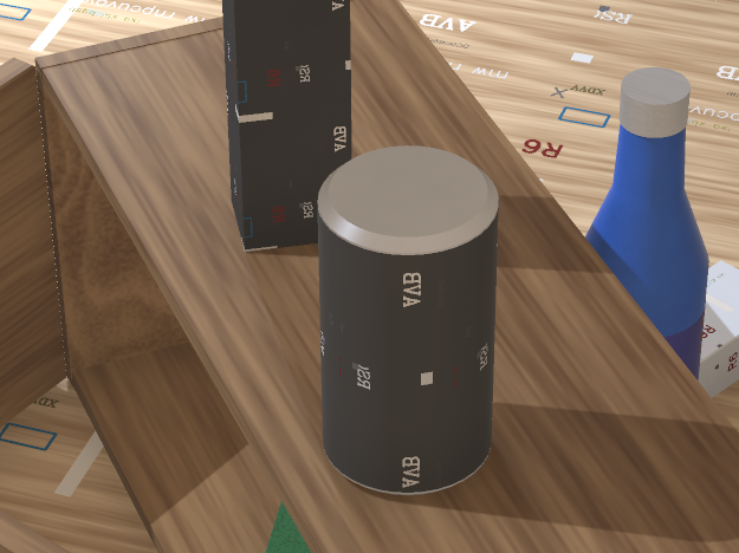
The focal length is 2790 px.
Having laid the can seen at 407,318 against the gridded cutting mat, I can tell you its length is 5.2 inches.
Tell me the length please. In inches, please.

5.2 inches.

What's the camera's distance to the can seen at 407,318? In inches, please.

39.6 inches.

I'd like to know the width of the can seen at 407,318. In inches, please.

2.5 inches.

